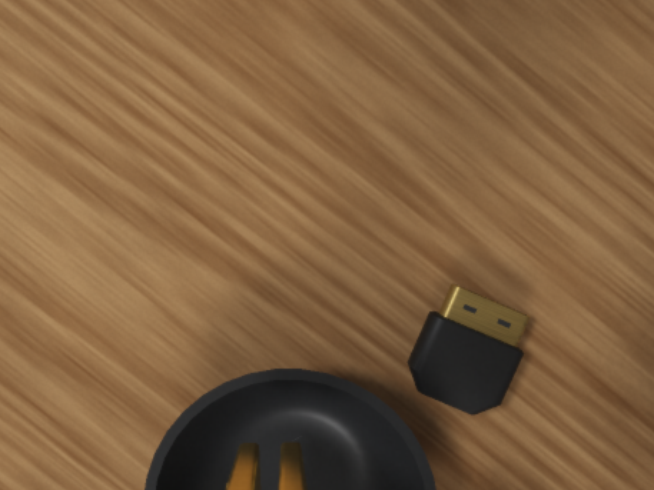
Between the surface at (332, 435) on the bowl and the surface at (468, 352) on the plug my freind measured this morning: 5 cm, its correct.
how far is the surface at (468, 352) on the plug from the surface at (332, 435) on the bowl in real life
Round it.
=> 5 cm.
